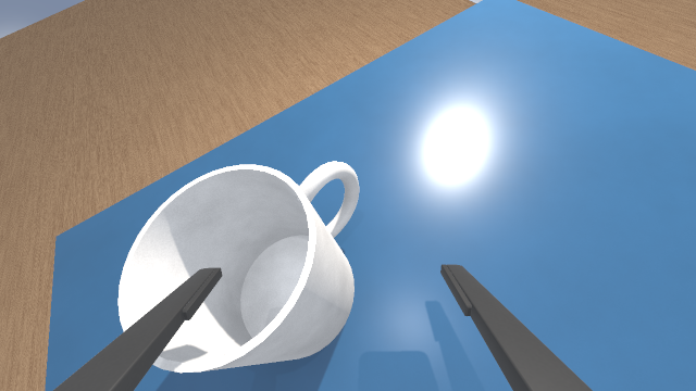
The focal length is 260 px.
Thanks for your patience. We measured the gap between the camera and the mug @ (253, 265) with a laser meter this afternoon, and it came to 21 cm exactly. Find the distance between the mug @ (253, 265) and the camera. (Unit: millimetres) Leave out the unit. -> 210
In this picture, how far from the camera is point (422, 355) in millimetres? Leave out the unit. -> 164
